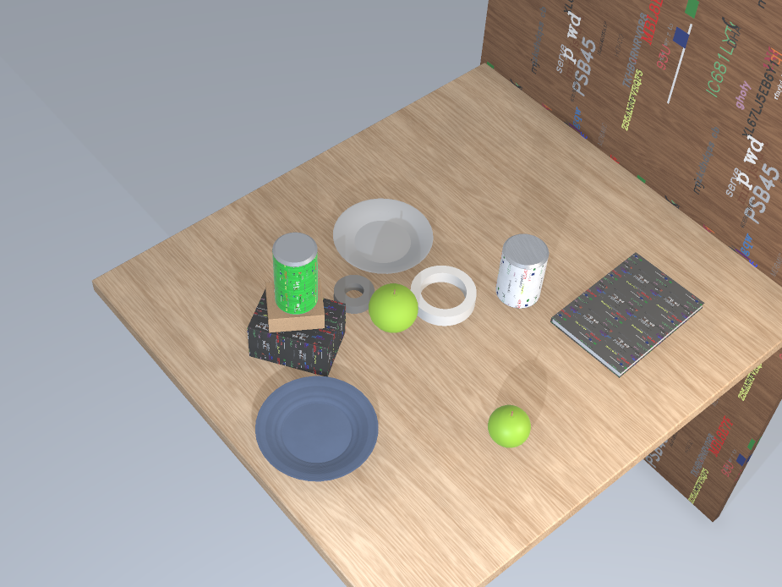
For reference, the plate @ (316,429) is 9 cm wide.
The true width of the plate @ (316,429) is 9 cm.
